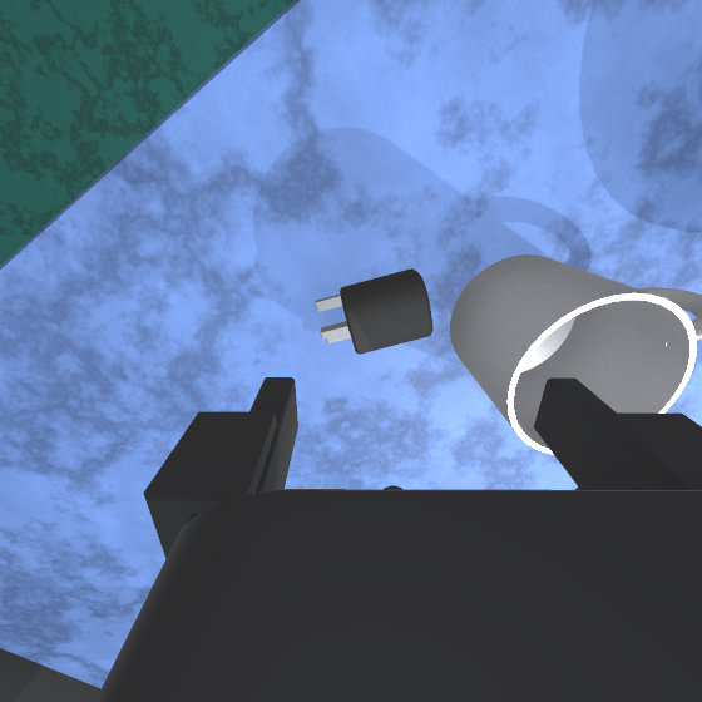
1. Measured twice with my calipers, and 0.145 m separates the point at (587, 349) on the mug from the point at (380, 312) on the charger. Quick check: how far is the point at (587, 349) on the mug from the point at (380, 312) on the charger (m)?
0.145
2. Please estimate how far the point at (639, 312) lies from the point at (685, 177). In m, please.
0.103
